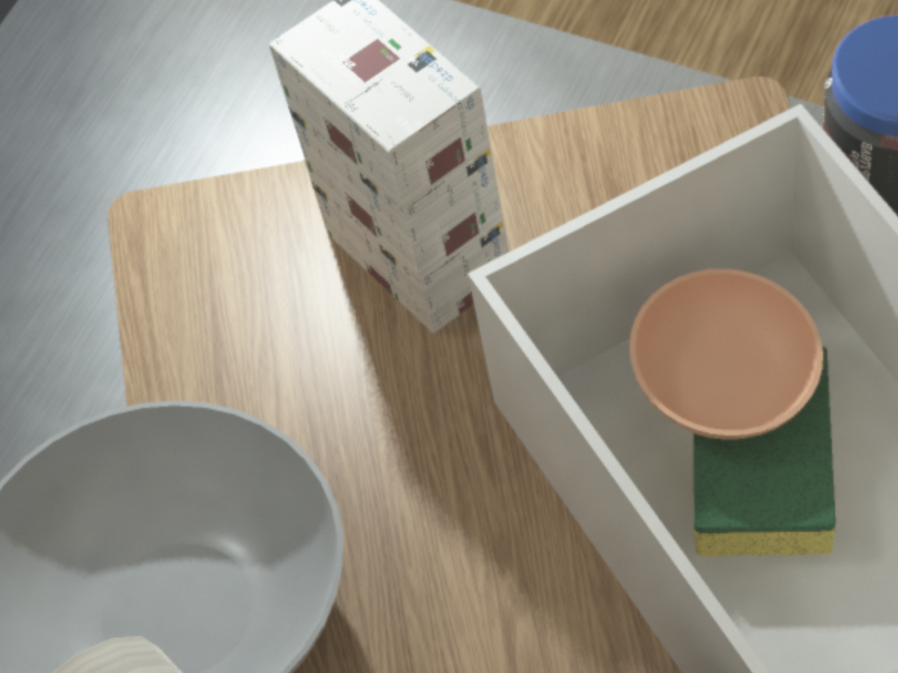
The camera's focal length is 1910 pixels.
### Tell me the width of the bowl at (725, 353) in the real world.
9.8 centimeters

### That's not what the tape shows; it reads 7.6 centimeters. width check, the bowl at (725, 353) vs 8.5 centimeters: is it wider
no

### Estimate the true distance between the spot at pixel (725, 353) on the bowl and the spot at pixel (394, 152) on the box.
15.9 centimeters

